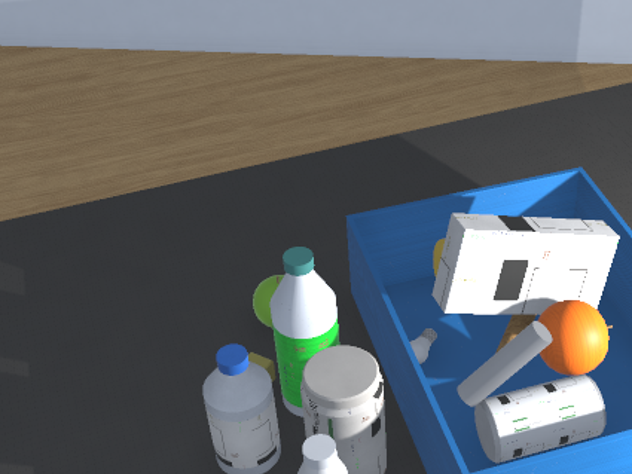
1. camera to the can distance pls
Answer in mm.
1031 mm.
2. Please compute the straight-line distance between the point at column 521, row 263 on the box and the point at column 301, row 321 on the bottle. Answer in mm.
Roughly 235 mm.
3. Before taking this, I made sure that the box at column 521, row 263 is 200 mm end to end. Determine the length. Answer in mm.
200 mm end to end.
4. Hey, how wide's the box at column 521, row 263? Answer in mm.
113 mm wide.
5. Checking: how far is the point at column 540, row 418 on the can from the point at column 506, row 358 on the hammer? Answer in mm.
It comes to 79 mm.
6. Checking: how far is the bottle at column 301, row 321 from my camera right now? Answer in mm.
The depth is 1108 mm.
